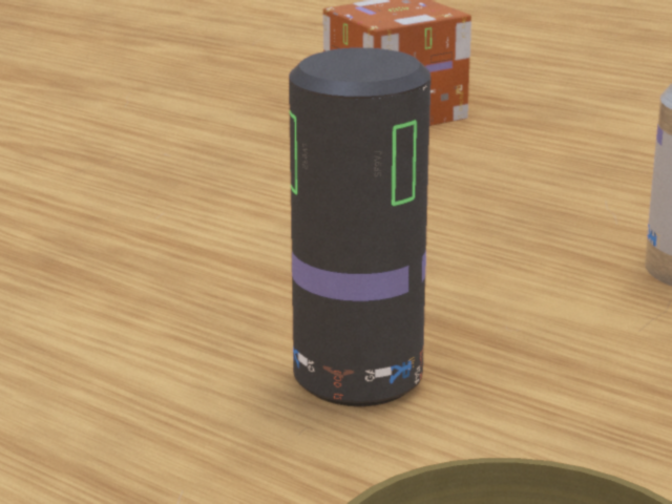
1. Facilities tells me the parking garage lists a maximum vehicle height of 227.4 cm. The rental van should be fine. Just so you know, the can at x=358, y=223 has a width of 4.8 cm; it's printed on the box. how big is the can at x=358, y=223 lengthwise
around 12.9 cm
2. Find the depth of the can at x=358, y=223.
around 49.4 cm
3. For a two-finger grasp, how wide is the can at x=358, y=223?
4.8 cm
